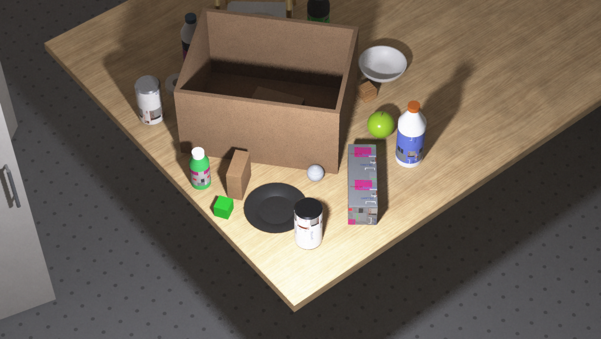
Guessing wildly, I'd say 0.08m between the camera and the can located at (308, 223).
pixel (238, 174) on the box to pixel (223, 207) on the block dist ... 0.09m.
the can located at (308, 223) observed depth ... 2.75m.
